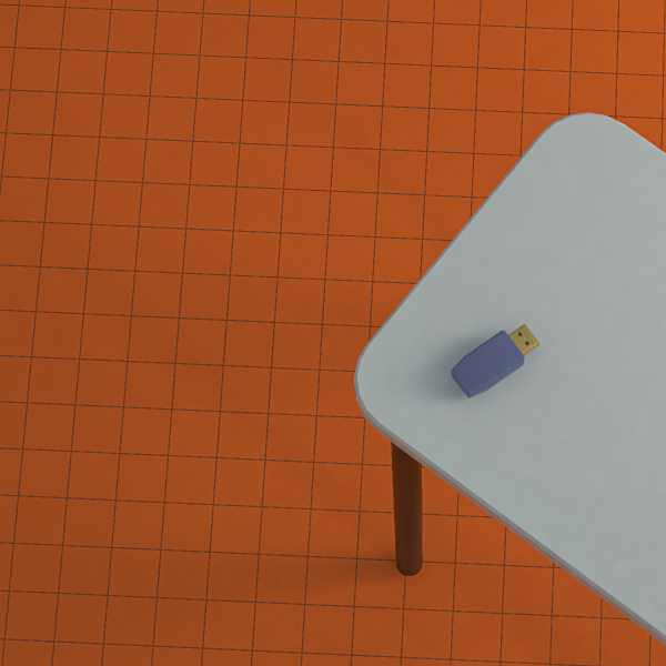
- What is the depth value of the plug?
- 0.909 metres
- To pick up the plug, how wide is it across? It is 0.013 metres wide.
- 0.013 metres
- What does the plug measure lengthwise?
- 0.029 metres
